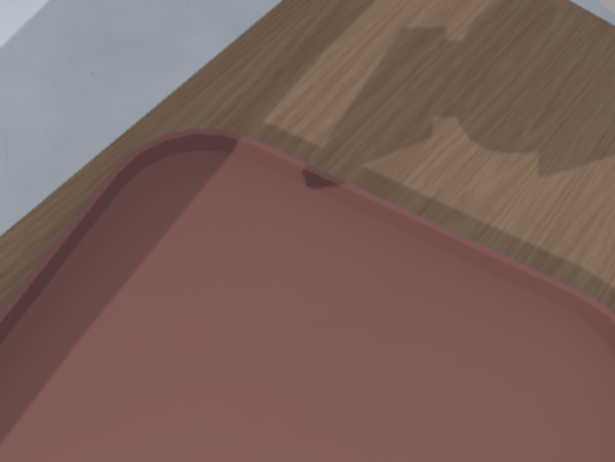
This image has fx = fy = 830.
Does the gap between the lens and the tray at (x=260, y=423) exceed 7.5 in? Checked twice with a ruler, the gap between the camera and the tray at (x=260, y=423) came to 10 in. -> Yes
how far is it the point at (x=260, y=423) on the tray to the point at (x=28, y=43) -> 7 in
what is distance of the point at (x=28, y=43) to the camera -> 12.8 in
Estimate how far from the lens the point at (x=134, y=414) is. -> 9.9 in
